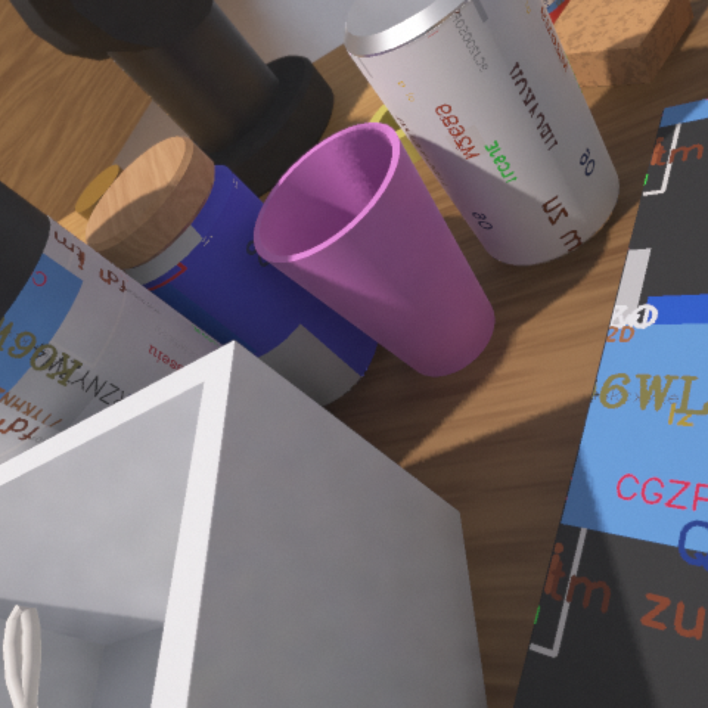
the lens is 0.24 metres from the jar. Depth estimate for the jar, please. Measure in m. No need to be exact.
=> 0.24
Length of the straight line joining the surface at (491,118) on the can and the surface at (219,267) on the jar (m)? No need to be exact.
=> 0.11
